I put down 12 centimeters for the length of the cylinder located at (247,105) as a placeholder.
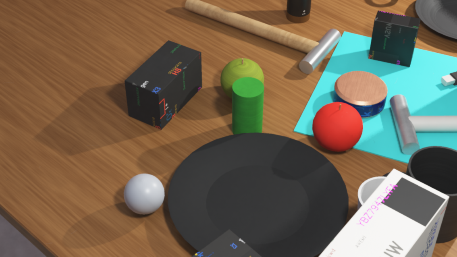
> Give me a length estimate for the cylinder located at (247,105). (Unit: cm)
That's around 8.6 centimeters.
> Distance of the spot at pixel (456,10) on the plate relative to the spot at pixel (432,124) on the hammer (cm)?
Approximately 35.8 centimeters.
